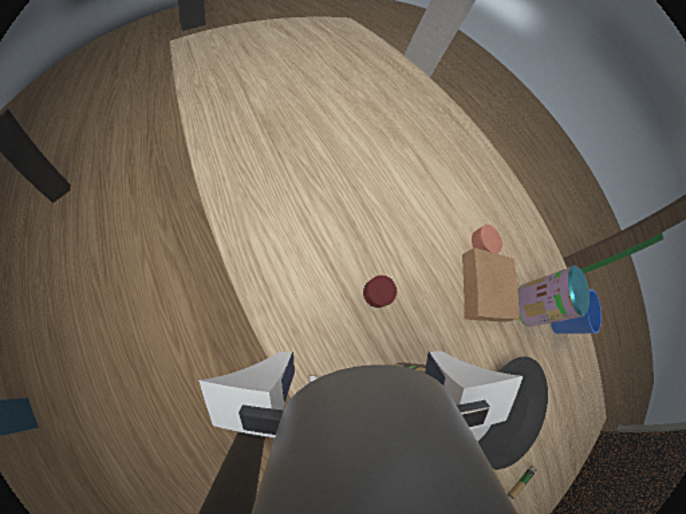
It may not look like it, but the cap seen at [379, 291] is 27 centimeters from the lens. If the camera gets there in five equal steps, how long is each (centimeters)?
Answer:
5.4 centimeters
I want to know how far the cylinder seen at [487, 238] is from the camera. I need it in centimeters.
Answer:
33 centimeters
